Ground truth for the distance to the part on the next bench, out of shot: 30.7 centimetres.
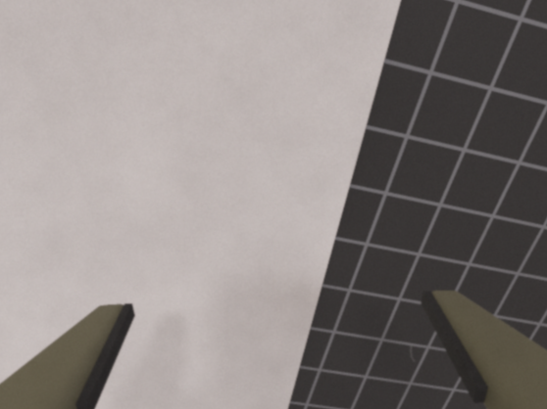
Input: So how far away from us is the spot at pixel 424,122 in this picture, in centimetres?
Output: Around 14.4 centimetres.
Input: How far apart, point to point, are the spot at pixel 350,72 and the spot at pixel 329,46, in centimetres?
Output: It's about 1.1 centimetres.
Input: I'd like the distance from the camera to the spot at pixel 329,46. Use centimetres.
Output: Close to 13 centimetres.
